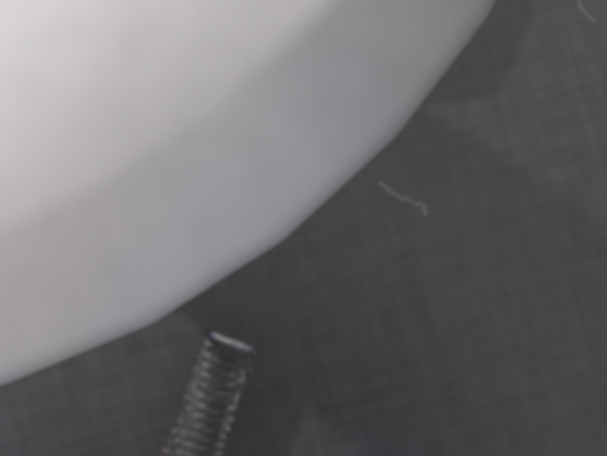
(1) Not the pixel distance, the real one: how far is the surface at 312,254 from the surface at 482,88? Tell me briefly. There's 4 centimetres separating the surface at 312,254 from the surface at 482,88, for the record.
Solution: Based on your figure, 4 centimetres.
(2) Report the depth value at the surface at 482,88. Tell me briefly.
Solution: 14.3 centimetres.
